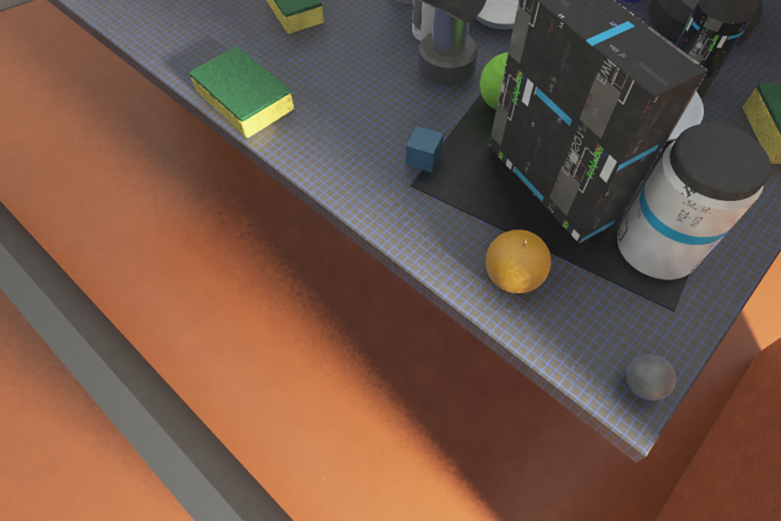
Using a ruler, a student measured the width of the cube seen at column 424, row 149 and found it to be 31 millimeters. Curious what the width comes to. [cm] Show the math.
True span ≈ 3.1 cm (from the question)
Answer: 3.1 cm
